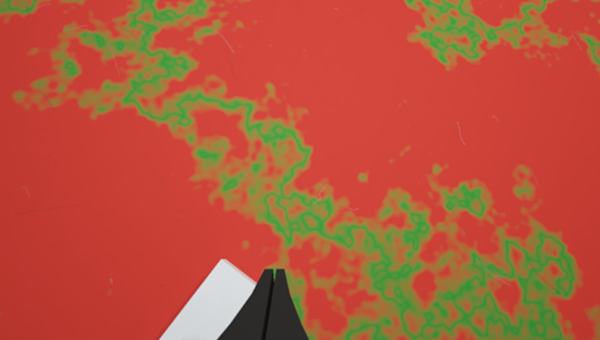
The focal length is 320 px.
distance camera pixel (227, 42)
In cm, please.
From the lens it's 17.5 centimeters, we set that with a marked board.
17.5
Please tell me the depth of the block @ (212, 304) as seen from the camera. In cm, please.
12.5
